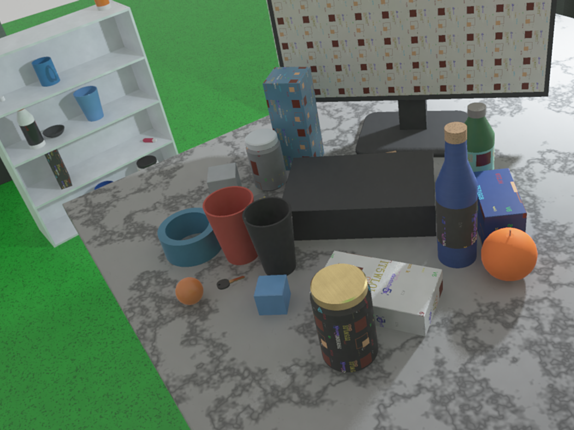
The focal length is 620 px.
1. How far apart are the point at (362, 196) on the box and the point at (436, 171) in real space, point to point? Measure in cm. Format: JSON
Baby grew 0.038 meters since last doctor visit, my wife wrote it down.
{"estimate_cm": 20.8}
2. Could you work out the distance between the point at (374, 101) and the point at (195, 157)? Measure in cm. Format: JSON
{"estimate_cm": 42.4}
